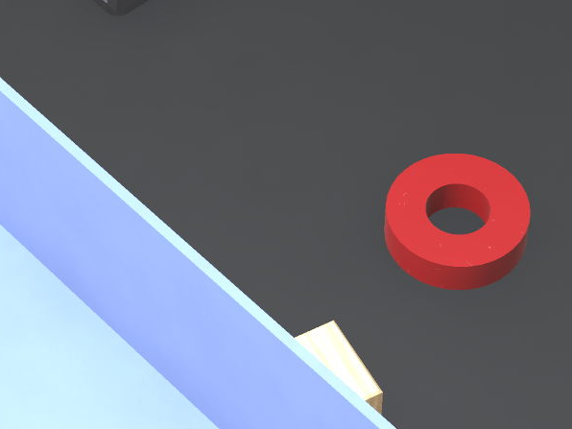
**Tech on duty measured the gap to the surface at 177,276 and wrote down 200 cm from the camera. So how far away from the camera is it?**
200 cm

